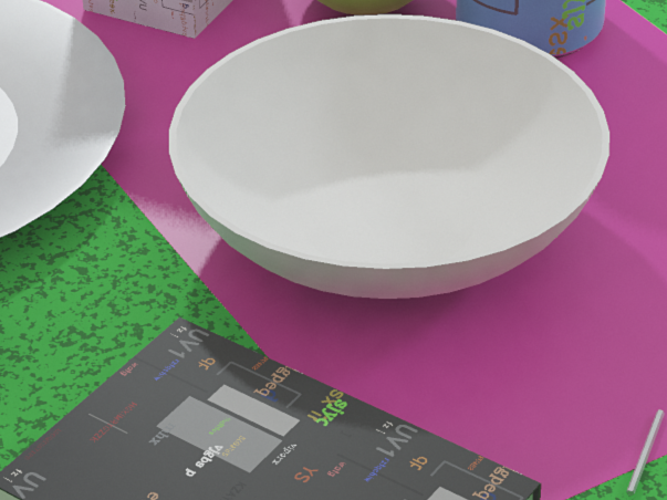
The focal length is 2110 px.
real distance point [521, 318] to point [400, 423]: 98 mm
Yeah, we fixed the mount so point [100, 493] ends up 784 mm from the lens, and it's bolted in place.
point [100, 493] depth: 784 mm
